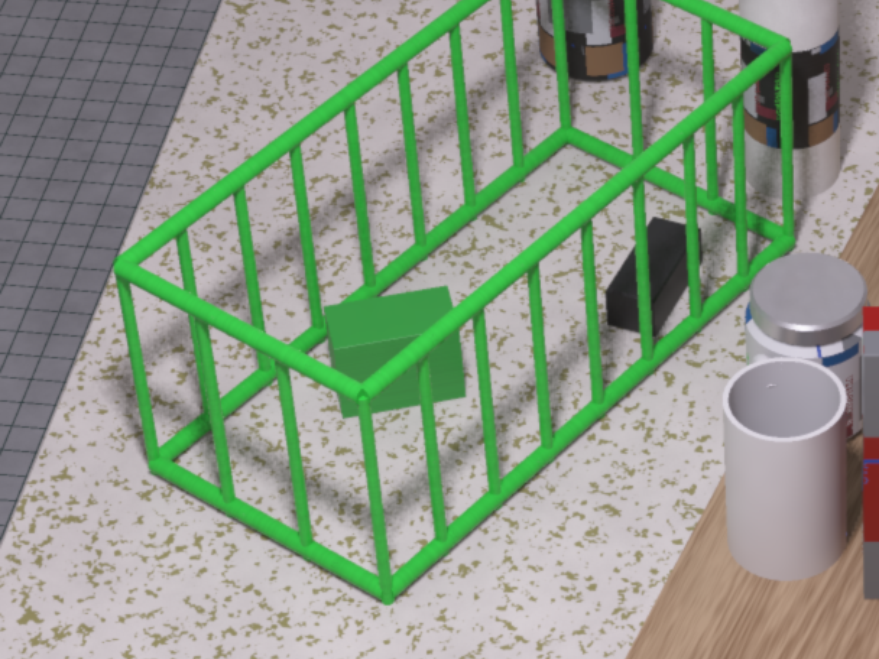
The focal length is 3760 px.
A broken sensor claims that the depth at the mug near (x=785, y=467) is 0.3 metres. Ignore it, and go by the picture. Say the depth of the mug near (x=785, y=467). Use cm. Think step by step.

Actual span ~ 12.3 cm
Endpoints: (783, 357), (788, 579)
Apparent span = sqrt((788 - 783)**2 + (579 - 357)**2) = 222 px
Distance = focal length * actual span / apparent span = 3760 * 12.3 / 222 = 208.3 cm
